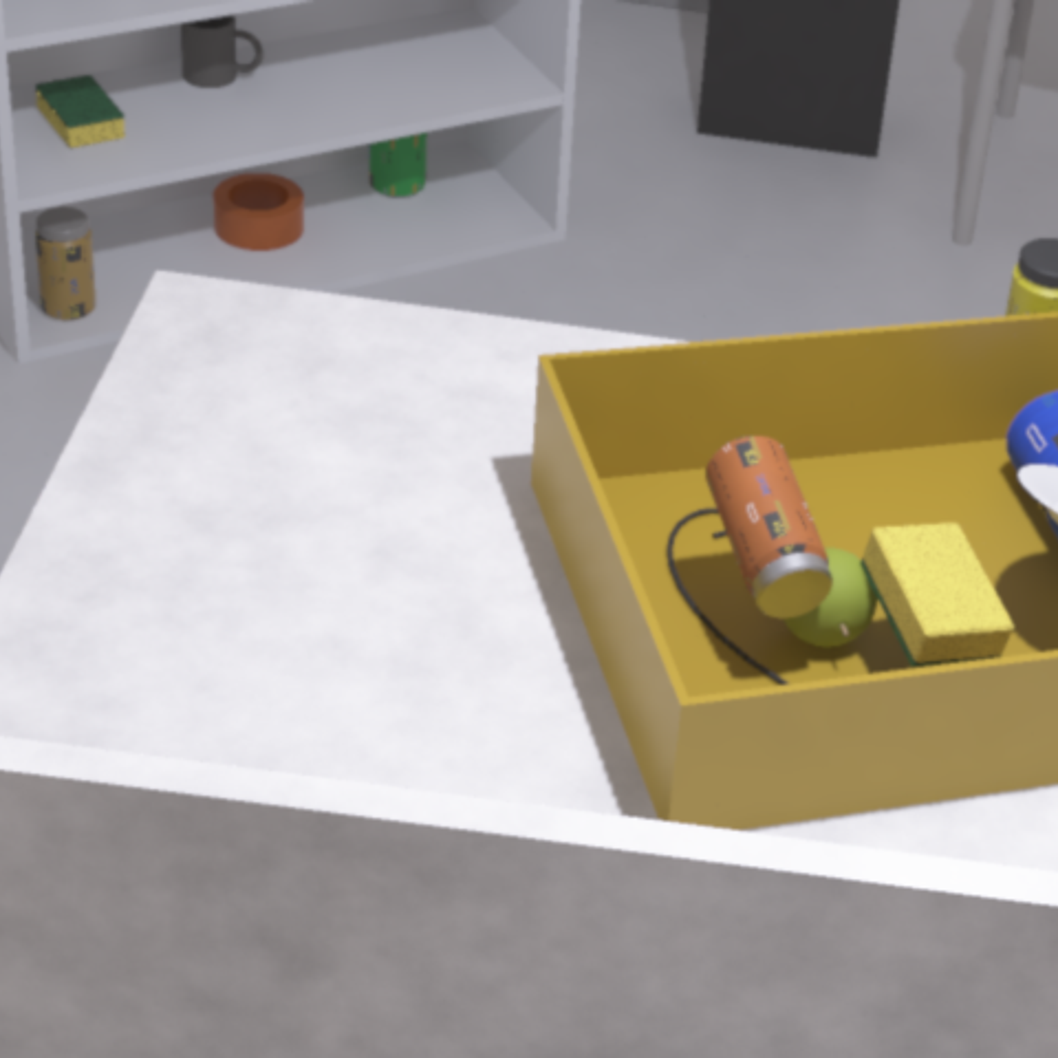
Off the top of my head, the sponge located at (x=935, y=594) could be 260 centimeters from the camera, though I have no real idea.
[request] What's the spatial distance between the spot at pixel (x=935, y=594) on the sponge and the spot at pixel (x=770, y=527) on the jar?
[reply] 12 centimeters
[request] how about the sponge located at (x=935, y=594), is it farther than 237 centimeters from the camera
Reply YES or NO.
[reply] NO
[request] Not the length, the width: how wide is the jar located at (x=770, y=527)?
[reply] 6 centimeters
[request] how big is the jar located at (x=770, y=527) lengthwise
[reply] 14 centimeters
